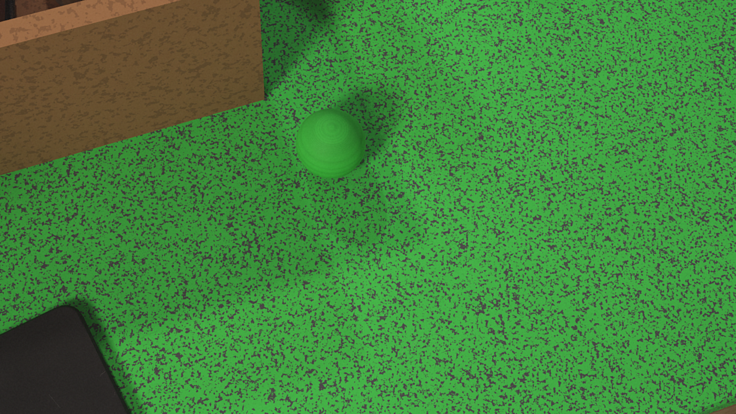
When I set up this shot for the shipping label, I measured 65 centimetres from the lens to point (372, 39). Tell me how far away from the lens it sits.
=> 65 centimetres
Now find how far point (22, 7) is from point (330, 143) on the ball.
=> 21.9 centimetres
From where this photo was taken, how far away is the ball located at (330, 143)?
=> 57.7 centimetres
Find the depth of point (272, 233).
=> 59.4 centimetres
